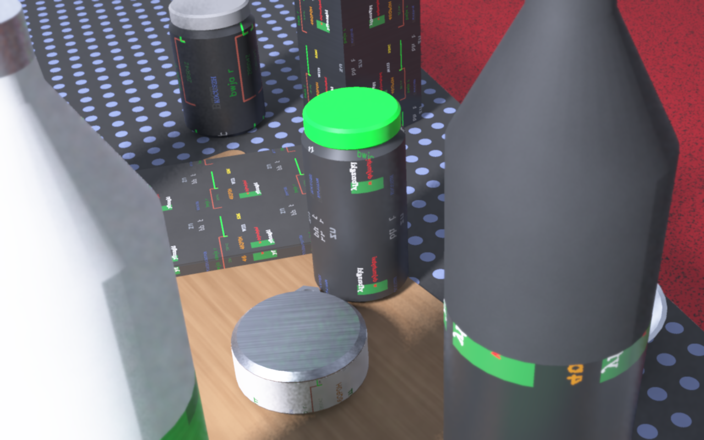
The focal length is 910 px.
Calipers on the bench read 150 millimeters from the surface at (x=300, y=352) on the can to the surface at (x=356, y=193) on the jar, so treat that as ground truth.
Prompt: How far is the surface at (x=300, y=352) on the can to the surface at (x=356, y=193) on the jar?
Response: 150 millimeters

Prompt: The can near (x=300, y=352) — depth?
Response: 765 millimeters

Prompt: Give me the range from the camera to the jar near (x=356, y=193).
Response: 812 millimeters

